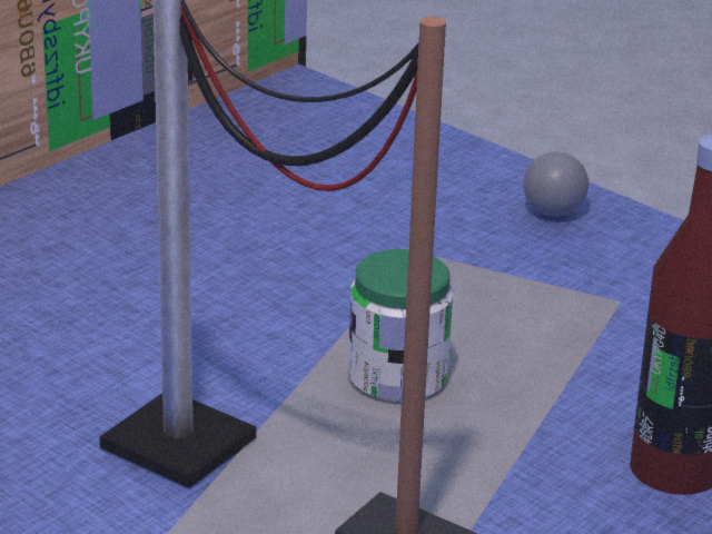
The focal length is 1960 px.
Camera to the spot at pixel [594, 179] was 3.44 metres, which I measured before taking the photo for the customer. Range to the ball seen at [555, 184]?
1.7 metres
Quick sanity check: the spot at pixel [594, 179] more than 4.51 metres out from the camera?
no
